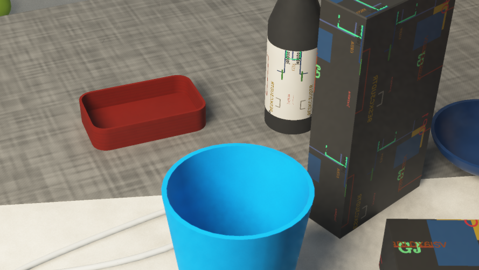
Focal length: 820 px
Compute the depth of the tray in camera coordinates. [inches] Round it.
28 in
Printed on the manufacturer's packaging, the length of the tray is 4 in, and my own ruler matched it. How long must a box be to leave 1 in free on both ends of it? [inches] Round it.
6 in
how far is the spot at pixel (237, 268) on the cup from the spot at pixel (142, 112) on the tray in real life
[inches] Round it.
11 in
